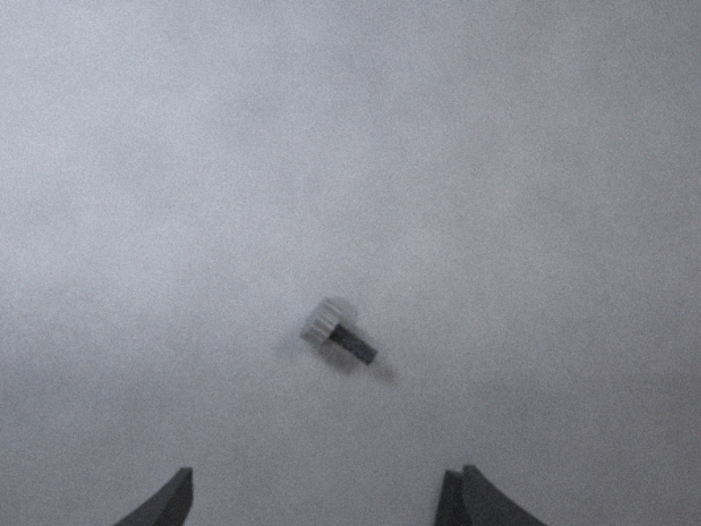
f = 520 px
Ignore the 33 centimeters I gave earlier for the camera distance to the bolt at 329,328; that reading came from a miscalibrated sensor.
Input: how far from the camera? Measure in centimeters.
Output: 40.2
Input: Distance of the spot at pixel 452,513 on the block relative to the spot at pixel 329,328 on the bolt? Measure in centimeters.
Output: 18.7
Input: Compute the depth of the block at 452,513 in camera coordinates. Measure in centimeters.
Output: 42.8
